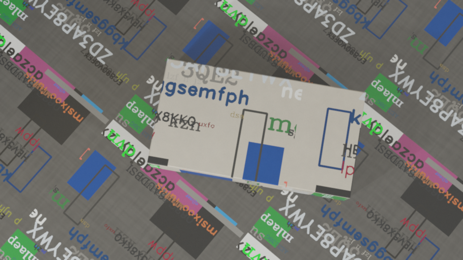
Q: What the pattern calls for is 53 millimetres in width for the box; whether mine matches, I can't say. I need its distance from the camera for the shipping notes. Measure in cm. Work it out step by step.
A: True size ≈ 9.4 cm
Edge pixels: (248, 184), (266, 75)
Size in pixels = √((266 - 248)² + (184 - 75)²) = 110 px
Focal length ≈ 740 px
Depth = focal length × true size / size in pixels = 740 × 9.4 / 110 = 63.2 cm
